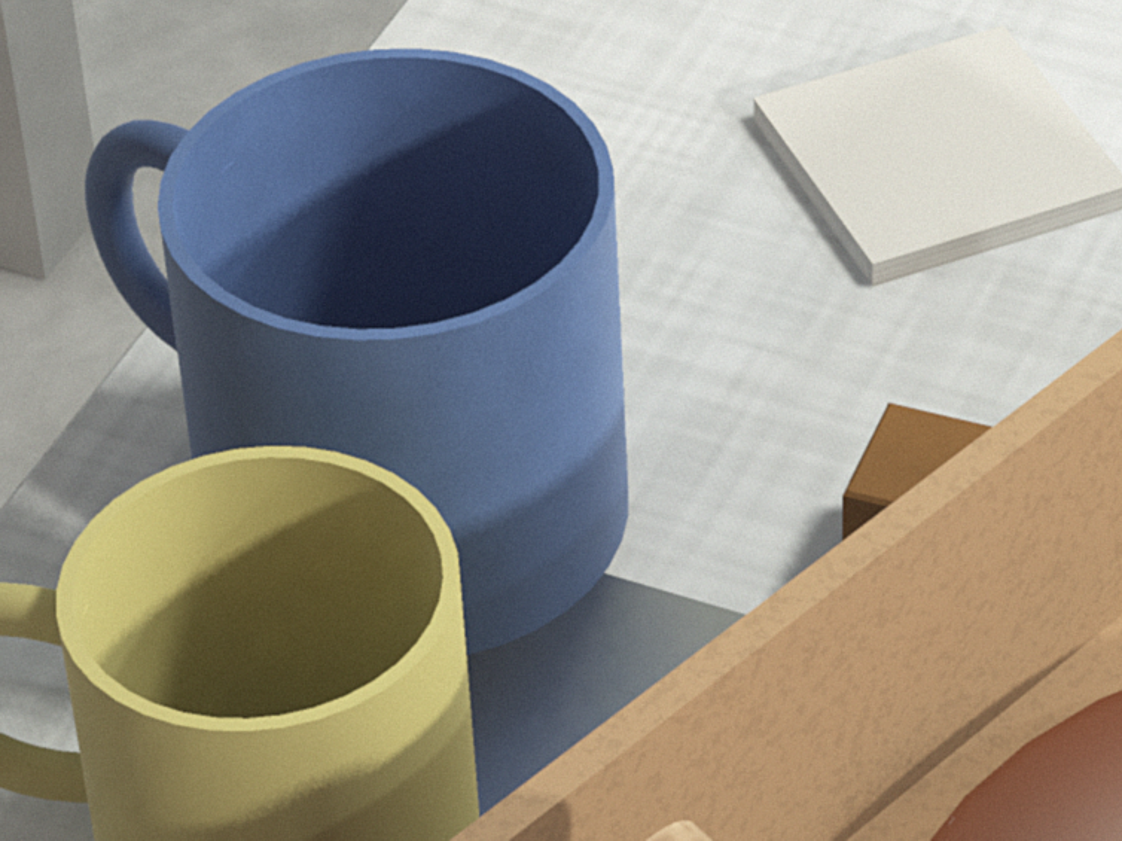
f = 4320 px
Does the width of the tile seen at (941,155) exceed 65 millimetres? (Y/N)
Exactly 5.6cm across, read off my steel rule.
N
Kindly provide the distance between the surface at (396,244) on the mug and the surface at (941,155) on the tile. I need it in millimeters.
117
